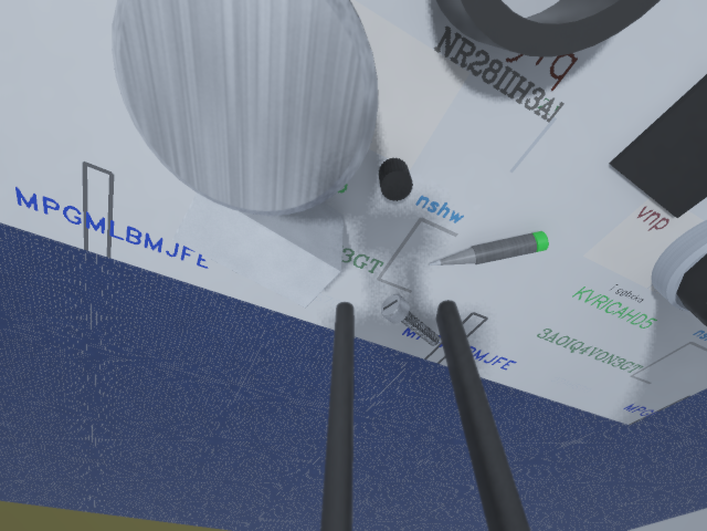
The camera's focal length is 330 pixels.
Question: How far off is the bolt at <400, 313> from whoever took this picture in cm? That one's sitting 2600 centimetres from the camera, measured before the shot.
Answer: About 27.2 centimetres, going by the photo. Is 2600 centimetres a typo?

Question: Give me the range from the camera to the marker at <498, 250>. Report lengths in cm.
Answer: 24.2 centimetres, roughly.

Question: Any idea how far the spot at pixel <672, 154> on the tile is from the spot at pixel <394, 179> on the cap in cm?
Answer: I'd say 17.6 centimetres.

